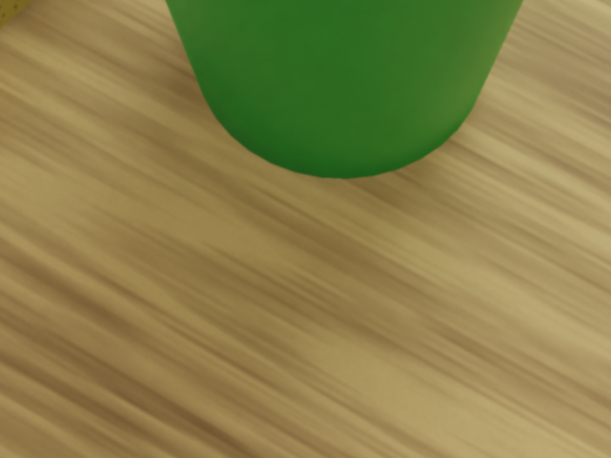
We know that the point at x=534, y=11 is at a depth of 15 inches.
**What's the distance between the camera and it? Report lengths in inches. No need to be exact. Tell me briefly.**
The depth is 15 inches.

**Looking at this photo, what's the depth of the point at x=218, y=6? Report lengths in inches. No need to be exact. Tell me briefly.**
It's 12 inches away.

